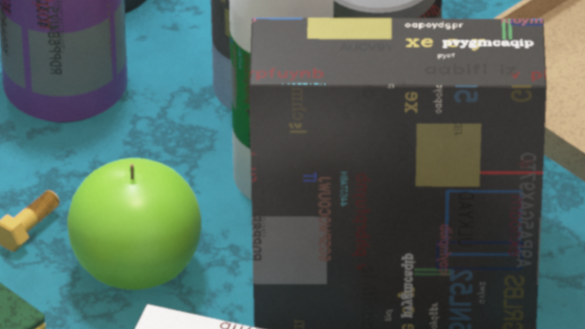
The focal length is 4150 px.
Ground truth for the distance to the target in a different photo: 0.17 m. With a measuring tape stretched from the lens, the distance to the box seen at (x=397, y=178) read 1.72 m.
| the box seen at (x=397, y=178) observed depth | 1.72 m |
